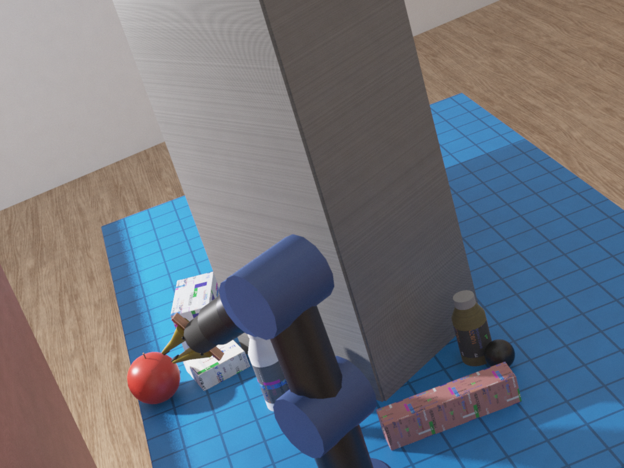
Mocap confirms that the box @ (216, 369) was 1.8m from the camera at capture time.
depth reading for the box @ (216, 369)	1.8m
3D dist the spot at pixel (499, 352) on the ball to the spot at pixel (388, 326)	0.17m
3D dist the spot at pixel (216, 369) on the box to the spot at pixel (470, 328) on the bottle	0.44m
